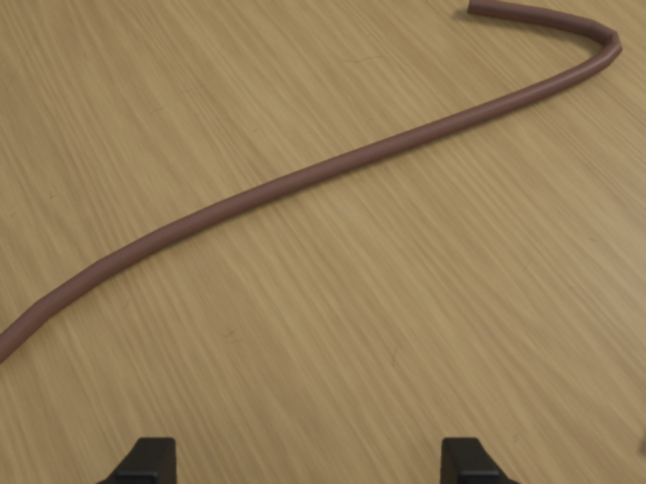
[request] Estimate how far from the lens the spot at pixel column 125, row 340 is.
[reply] About 17.3 centimetres
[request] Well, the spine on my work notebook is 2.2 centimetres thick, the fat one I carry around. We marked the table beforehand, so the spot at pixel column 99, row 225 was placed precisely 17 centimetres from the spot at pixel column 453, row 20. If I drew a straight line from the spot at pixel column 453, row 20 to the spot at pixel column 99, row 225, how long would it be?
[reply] 17 centimetres
